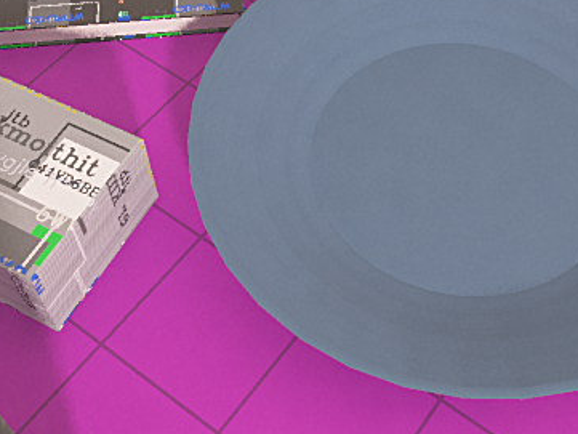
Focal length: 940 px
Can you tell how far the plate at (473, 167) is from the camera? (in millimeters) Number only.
350
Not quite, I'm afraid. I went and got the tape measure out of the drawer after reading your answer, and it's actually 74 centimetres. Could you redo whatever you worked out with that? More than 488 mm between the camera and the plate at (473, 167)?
Yes
